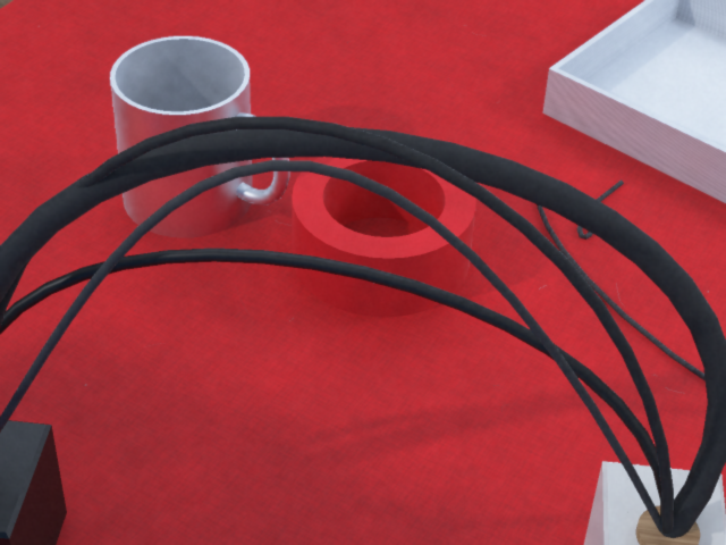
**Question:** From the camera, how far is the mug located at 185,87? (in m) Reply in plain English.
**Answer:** The distance from the camera to the mug located at 185,87 is 0.93 m.

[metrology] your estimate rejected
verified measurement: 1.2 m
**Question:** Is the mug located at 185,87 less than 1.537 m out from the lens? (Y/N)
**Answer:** Y.

